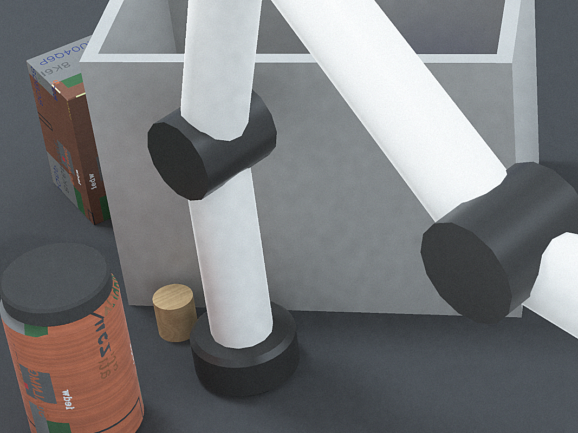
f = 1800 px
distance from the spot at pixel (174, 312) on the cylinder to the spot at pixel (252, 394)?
roughly 9.3 cm
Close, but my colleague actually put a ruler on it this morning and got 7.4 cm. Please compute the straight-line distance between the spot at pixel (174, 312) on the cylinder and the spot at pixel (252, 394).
7.4 cm, as you mentioned.
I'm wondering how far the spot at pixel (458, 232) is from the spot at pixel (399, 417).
31.7 cm
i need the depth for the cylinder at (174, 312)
105.6 cm.
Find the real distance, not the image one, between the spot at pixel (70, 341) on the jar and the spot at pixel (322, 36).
I get 26 cm.
